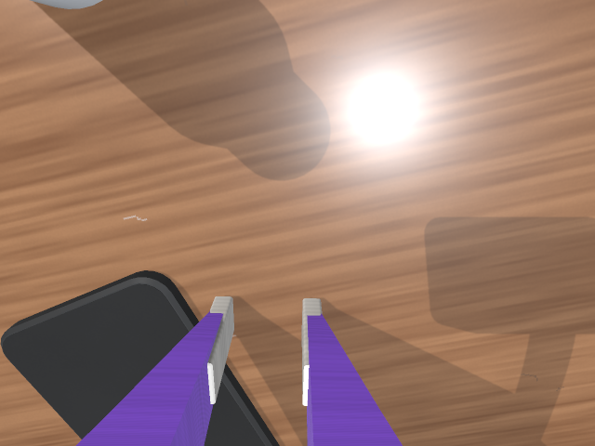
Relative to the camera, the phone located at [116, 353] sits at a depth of 146 millimetres.
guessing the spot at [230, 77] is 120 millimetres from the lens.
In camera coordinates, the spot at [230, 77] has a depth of 115 millimetres.
